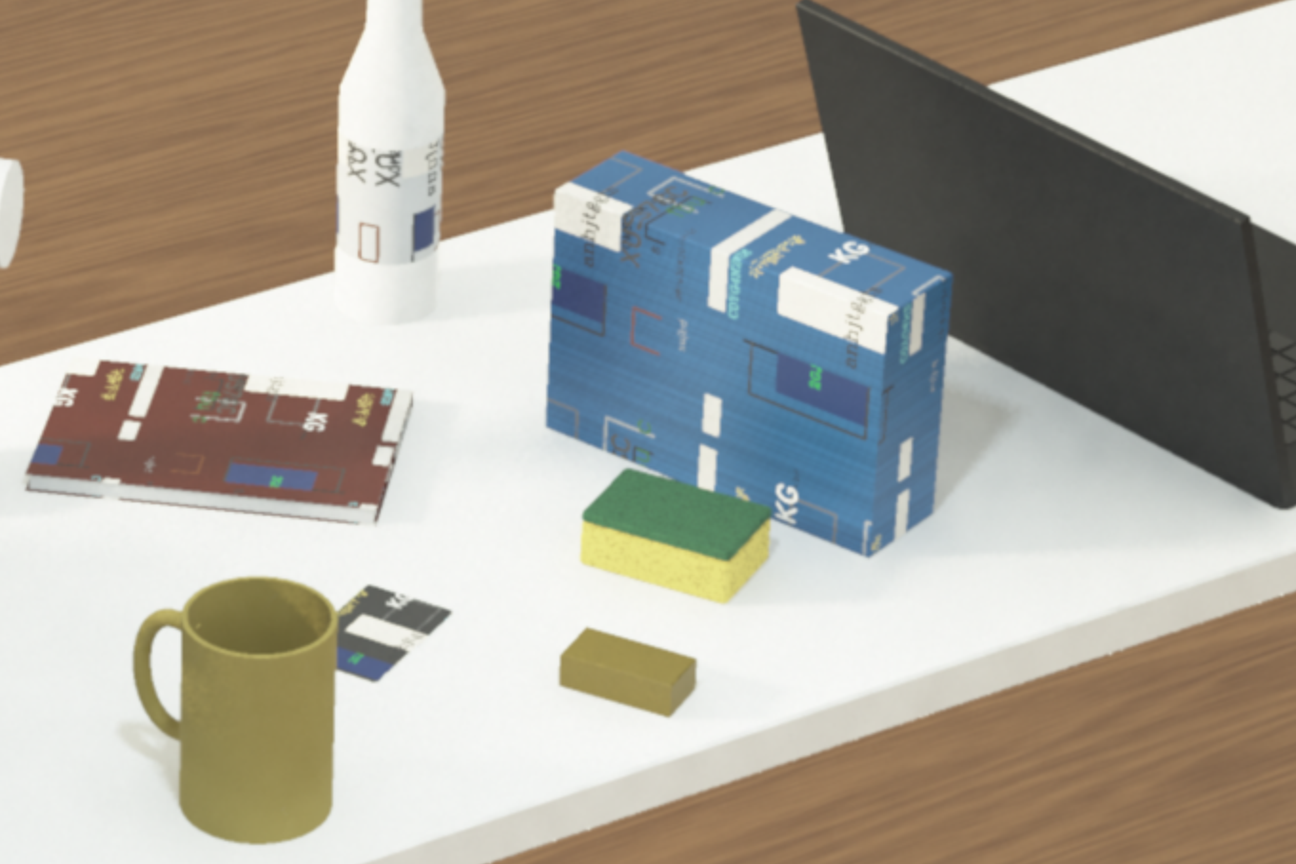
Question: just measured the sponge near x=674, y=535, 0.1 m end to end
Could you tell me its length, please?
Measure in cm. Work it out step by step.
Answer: True span = 10.0 cm (your figure)
So the length is 10.0 cm.
